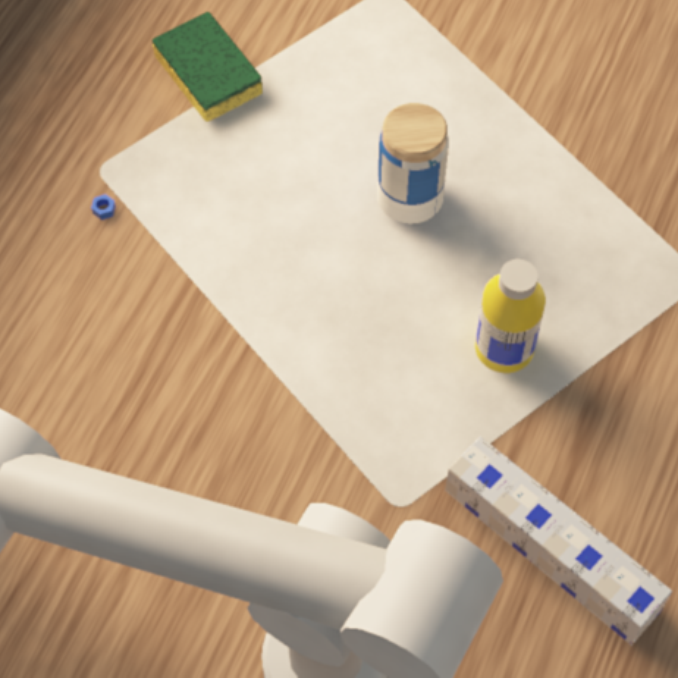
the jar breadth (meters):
0.06
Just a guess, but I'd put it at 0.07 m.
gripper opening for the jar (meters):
0.06
